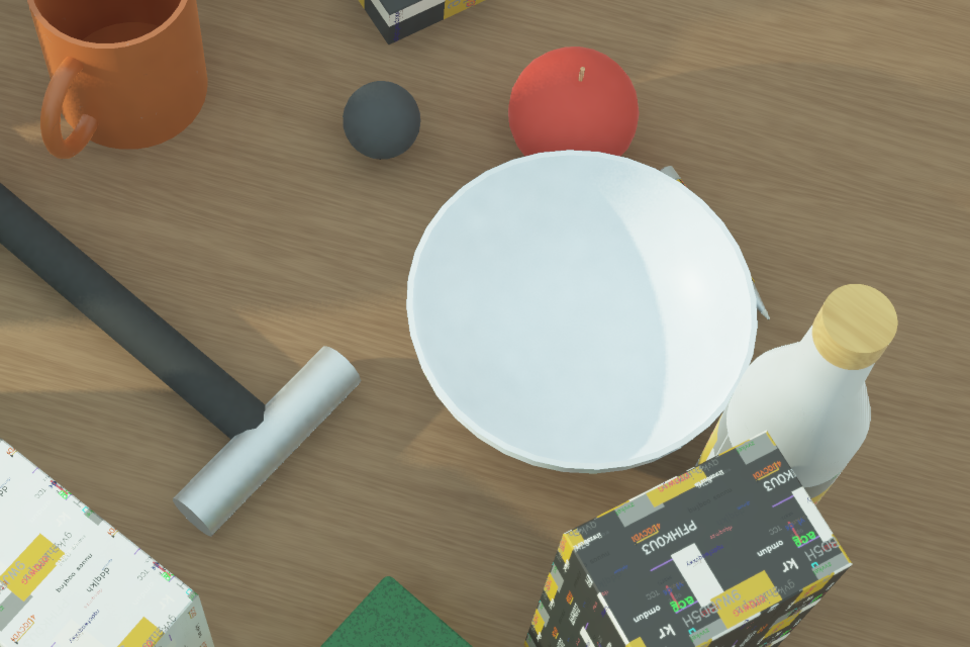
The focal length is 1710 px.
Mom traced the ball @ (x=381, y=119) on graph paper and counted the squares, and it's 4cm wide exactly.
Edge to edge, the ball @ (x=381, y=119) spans 4cm.
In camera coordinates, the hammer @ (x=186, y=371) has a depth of 83cm.
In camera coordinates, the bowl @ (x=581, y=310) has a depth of 88cm.
